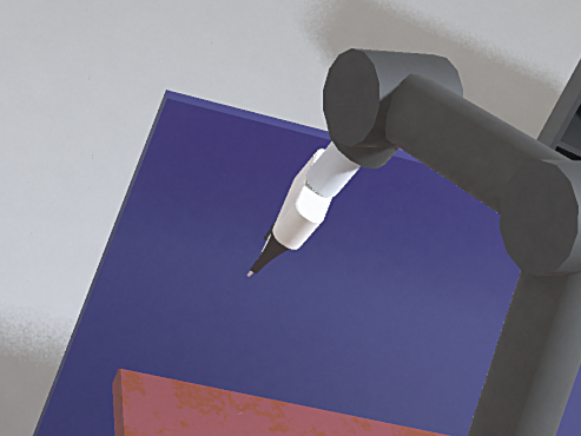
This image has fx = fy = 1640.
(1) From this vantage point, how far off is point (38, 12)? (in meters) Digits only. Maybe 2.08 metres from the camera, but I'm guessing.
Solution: 4.05
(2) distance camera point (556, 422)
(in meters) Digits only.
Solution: 1.55
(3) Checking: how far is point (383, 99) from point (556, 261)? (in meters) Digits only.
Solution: 0.34
